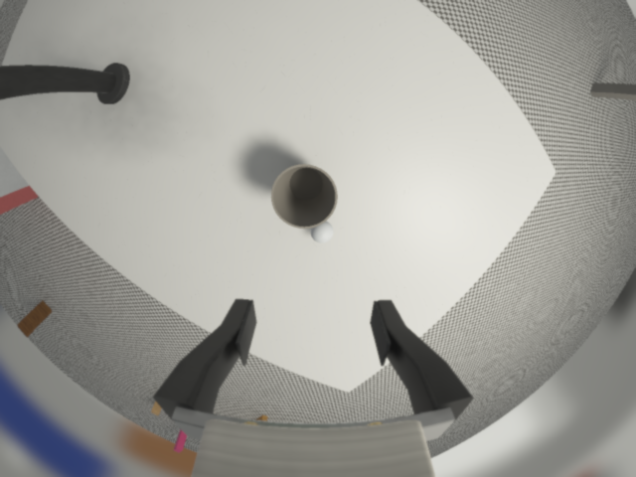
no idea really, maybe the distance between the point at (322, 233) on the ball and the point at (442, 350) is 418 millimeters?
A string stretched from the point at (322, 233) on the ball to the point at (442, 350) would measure 1723 millimeters.
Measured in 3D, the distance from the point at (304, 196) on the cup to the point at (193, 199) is 214 millimeters.
